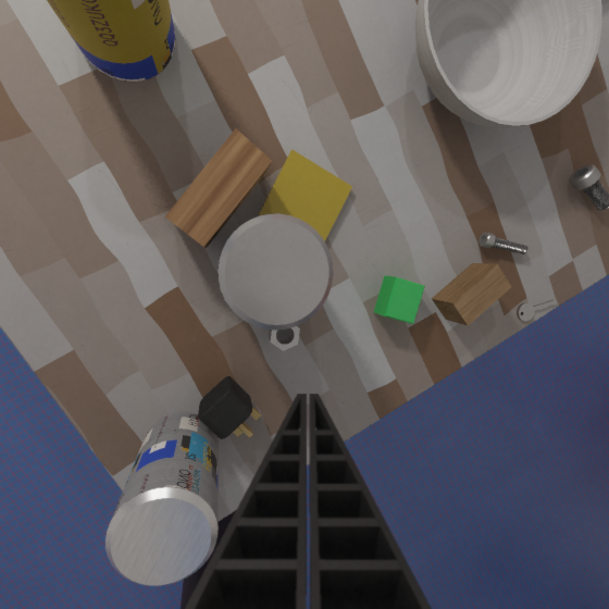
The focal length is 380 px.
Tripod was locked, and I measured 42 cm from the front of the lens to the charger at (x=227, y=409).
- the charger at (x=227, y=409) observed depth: 42 cm.
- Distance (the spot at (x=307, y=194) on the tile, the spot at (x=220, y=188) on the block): 12 cm.
